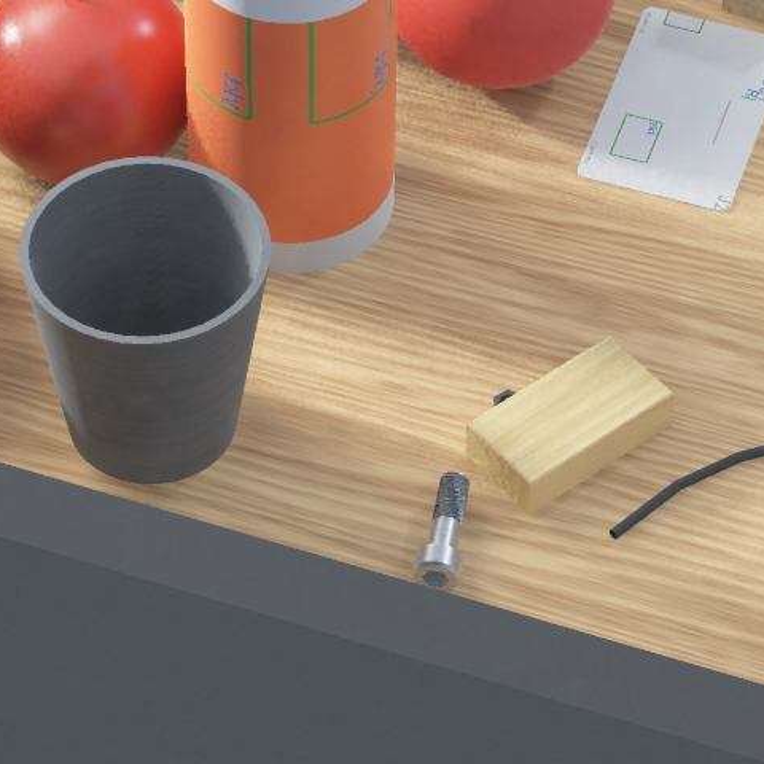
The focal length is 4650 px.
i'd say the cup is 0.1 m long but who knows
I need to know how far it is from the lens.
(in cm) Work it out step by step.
True size ≈ 10.3 cm
Edges: (118, 160), (208, 465)
Apparent size = sqrt((208 - 118)^2 + (465 - 160)^2) = 318 px
Distance from the camera = focal length * true size / apparent size = 4650 * 10.3 / 318 = 150.6 cm
